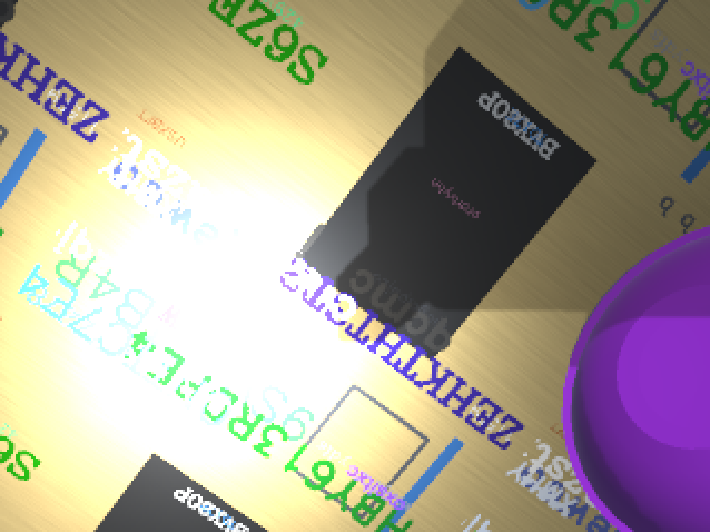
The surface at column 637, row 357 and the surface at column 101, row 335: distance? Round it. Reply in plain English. Looks like 21 cm.
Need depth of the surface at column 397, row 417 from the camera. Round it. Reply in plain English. 28 cm.
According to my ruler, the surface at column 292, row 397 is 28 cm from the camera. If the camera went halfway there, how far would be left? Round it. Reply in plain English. Going by the figure you gave, it's 14 cm.
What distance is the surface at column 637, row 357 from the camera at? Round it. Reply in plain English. Depth: 27 cm.
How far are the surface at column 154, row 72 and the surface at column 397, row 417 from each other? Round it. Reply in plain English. It comes to 16 cm.
